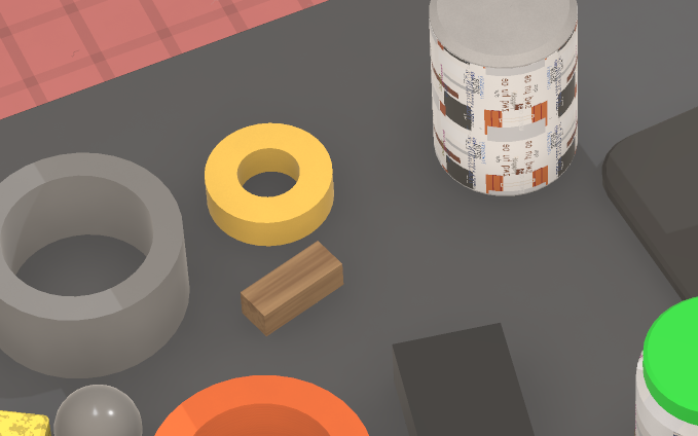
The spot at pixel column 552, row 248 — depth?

2.25m.

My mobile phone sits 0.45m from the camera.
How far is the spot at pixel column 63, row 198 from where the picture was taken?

2.24m.

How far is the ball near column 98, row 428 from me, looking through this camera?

2.14m.

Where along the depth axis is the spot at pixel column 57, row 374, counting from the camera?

2.21m.

